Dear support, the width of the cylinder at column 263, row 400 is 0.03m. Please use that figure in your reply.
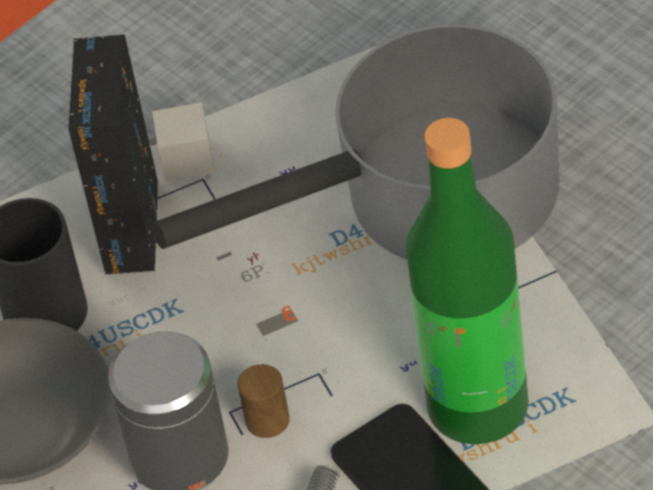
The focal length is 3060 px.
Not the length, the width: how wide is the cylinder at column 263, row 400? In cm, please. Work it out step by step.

Actual span ≈ 3.0 cm (as stated)
There's nothing to calculate: the width is 3.0 cm.
